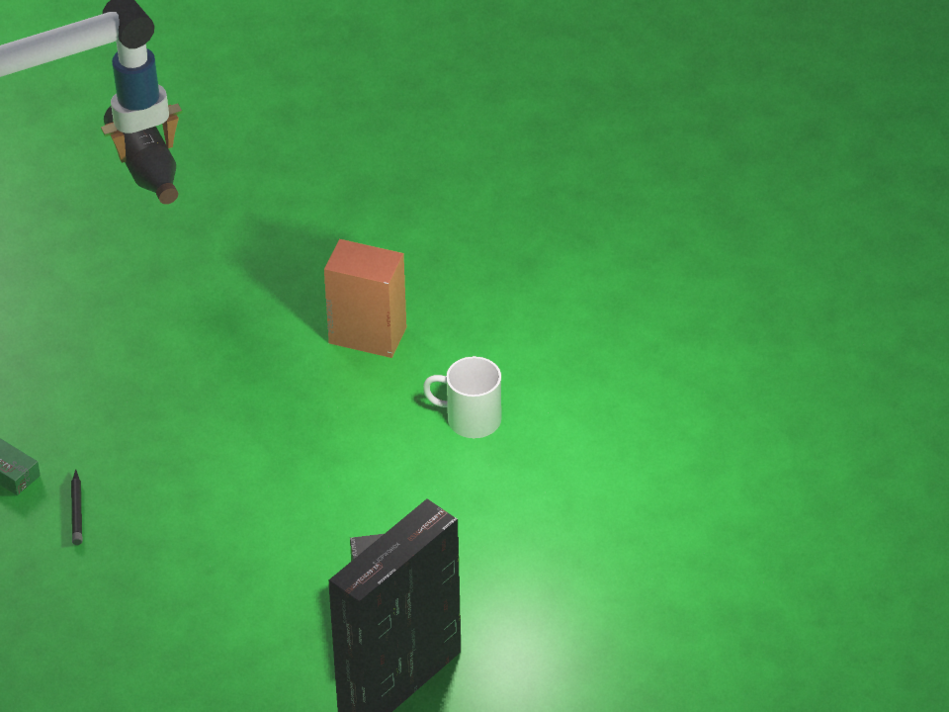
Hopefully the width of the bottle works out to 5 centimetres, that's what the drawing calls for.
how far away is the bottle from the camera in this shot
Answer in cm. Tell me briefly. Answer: About 486 centimetres from the camera.
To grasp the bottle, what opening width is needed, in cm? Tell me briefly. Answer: Close to 6 centimetres.
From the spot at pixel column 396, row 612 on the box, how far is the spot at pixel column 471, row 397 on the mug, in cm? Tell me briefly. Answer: Estimated: 51 centimetres.
